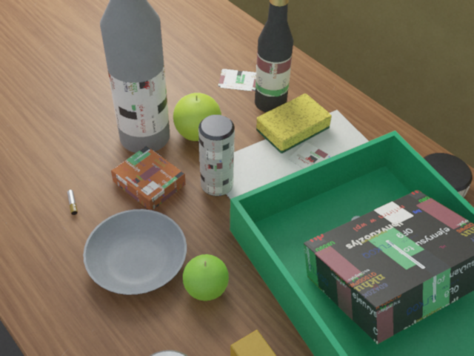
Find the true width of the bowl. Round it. 15 centimeters wide.
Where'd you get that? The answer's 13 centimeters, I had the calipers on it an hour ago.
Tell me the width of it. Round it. The answer is 13 centimeters.
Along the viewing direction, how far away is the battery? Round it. 85 centimeters from the camera.
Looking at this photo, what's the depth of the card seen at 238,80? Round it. Depth: 105 centimeters.
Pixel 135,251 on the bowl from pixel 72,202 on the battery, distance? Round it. Straight line: 12 centimeters.
